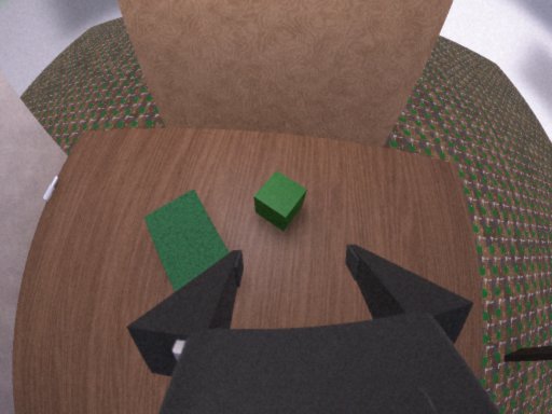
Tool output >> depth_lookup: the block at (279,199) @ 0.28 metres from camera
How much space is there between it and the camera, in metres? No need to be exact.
0.28
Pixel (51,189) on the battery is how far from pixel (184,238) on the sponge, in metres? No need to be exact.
0.34
